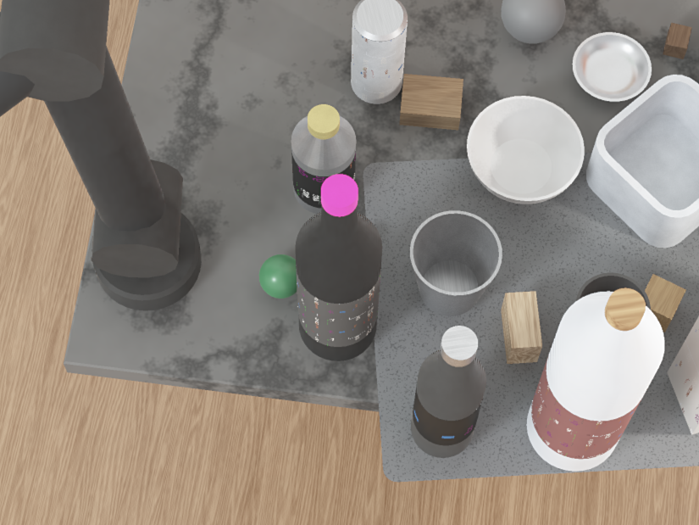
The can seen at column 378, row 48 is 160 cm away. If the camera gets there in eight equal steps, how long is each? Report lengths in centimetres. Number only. 20
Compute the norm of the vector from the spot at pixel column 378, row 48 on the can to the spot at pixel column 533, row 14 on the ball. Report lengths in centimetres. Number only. 18
